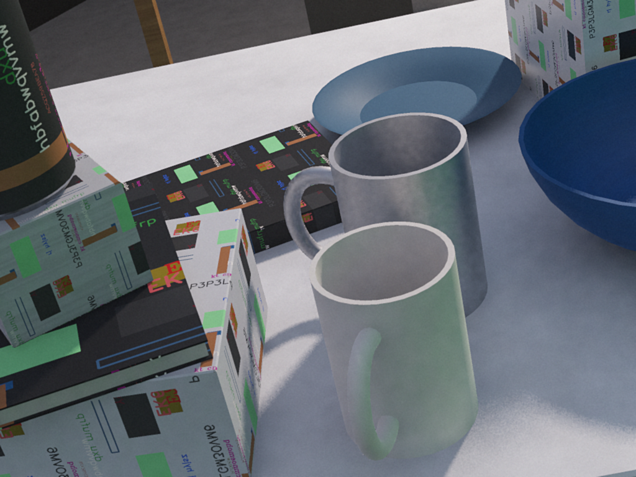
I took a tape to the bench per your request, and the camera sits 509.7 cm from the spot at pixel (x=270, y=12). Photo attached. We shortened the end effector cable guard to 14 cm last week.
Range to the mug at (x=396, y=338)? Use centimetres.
about 64.8 cm
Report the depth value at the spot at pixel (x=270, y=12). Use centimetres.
509.7 cm
